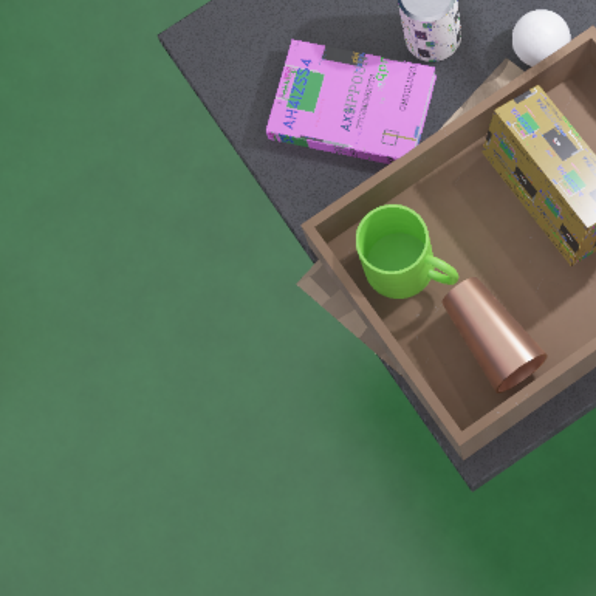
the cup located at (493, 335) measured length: 0.13 m
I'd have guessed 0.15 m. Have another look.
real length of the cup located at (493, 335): 0.13 m
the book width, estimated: 0.12 m
